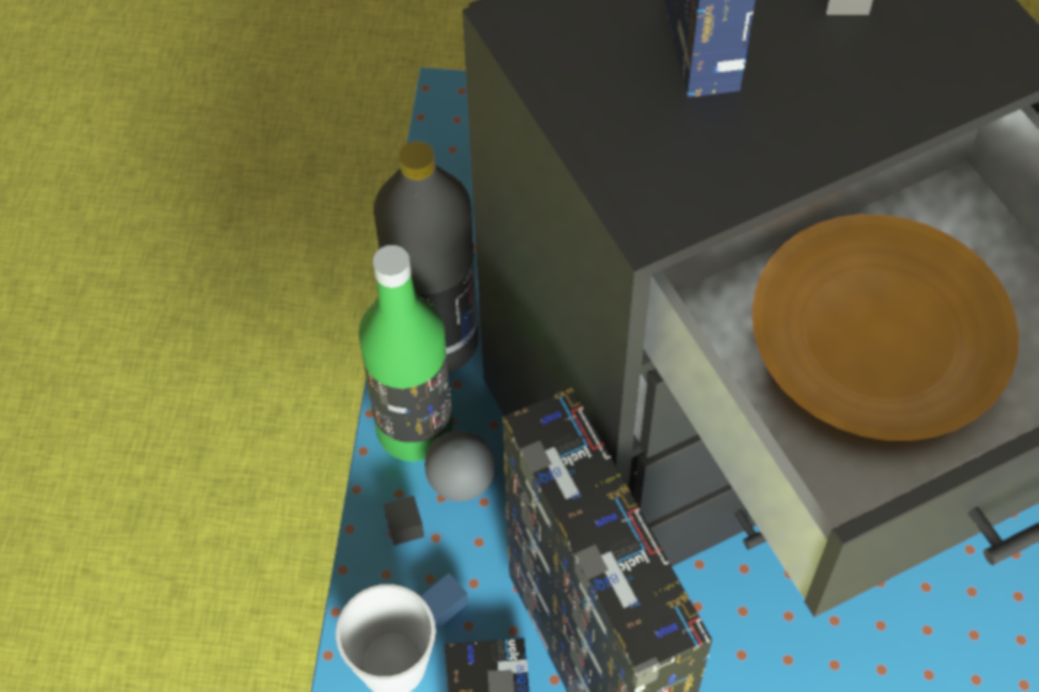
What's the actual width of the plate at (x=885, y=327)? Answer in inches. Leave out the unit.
7.1
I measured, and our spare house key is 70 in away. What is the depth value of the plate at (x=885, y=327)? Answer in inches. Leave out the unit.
45.1
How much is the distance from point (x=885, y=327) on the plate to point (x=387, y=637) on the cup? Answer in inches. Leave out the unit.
22.6
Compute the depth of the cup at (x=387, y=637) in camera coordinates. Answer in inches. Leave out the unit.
58
